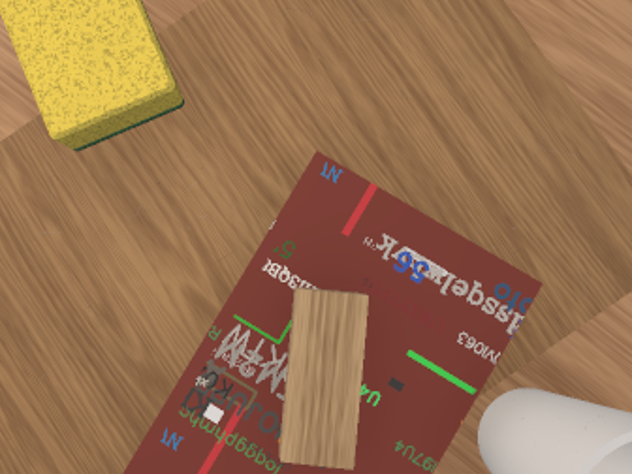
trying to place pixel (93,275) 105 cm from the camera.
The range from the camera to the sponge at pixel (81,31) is 29 cm.
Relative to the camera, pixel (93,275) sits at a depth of 32 cm.
